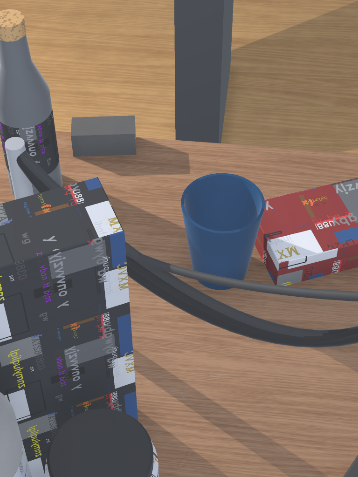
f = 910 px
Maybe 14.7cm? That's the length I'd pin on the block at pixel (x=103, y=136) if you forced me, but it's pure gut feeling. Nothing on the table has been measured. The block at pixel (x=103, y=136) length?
That's around 7.6cm.
